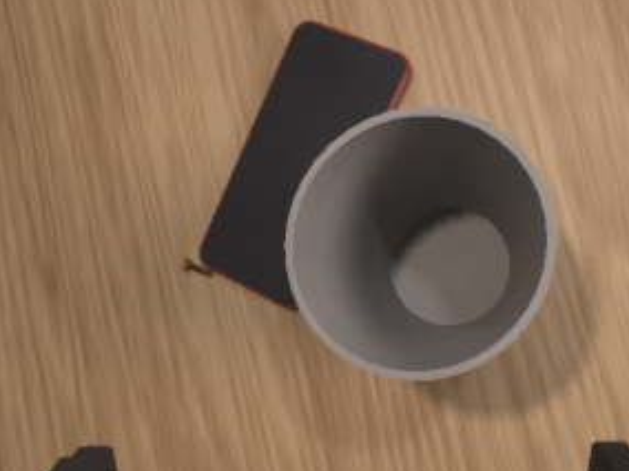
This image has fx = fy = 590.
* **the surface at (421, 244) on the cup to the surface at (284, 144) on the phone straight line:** 9.1 centimeters
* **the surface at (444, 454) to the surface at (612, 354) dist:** 9.3 centimeters
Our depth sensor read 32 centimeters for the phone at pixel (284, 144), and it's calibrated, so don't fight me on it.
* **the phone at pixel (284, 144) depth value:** 32 centimeters
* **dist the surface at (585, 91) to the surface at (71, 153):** 28.9 centimeters
